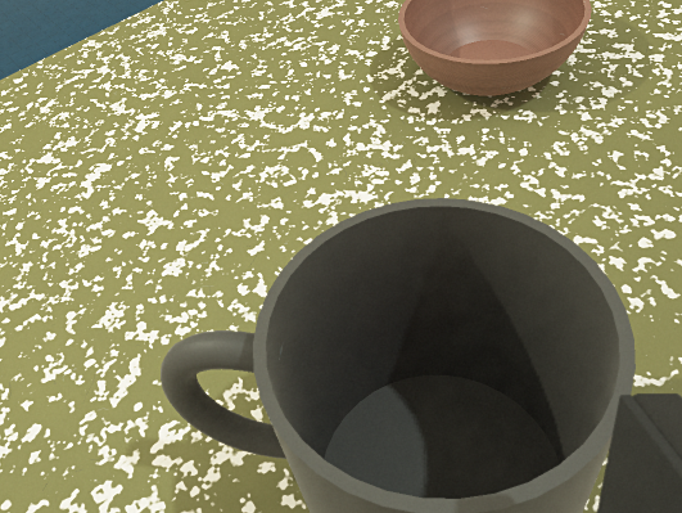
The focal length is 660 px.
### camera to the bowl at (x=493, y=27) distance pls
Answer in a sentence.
The depth is 0.37 m.

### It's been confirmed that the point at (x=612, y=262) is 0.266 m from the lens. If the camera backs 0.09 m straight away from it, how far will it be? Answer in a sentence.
It works out to 0.356 m.

